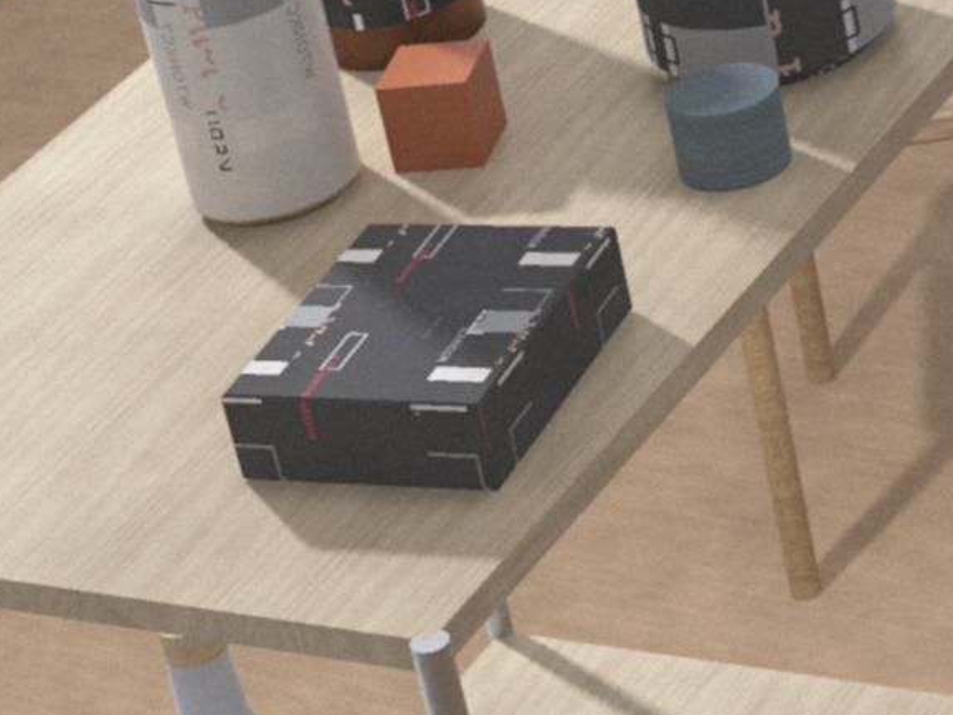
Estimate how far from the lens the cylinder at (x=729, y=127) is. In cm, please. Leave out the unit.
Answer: 109.6
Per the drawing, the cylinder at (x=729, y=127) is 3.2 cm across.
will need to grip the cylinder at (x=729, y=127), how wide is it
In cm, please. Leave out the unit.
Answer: 3.2
